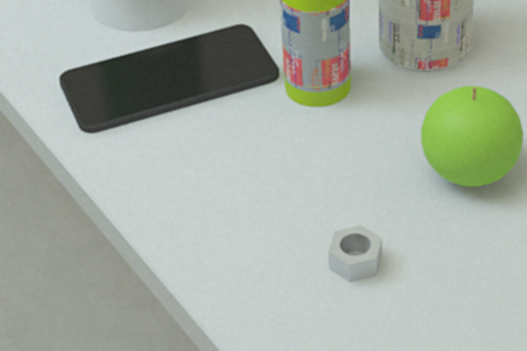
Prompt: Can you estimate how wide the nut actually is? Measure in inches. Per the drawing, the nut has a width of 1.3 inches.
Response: 1.3 inches

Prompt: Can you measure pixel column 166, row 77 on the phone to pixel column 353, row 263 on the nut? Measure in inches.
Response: 9.6 inches

